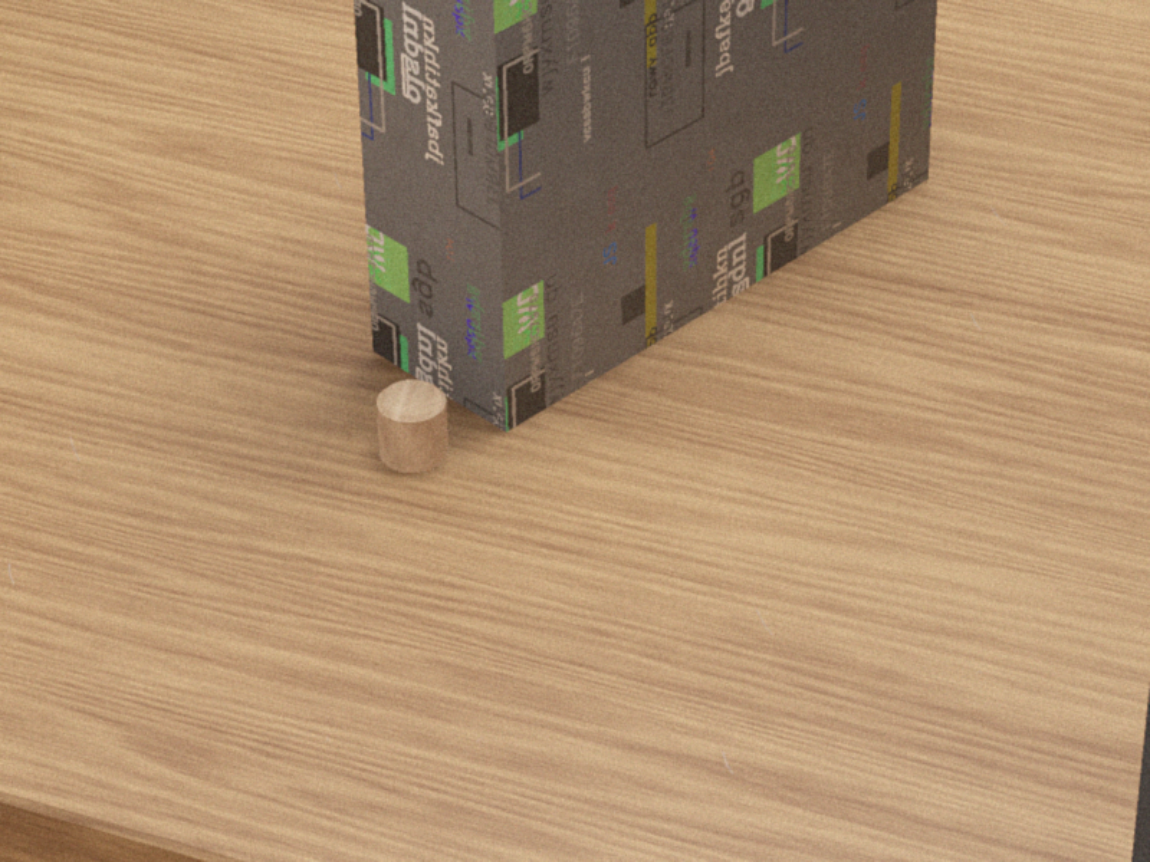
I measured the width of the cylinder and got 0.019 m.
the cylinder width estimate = 0.019 m
